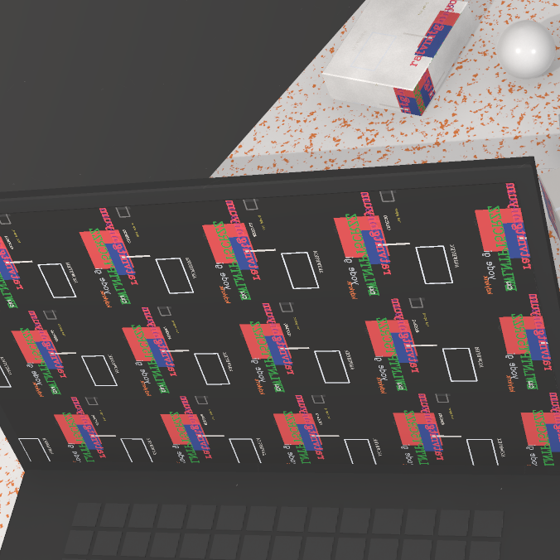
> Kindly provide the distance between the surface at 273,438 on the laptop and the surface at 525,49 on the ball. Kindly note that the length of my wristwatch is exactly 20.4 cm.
33.1 cm
